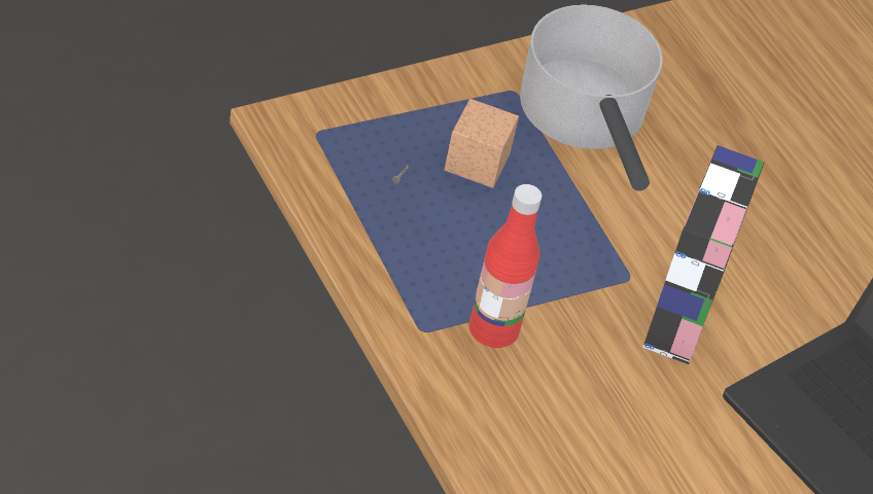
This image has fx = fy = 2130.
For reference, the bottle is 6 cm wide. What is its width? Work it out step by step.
Physical size = 6.0 cm (given)
There's nothing to calculate: the width is 6.0 cm.
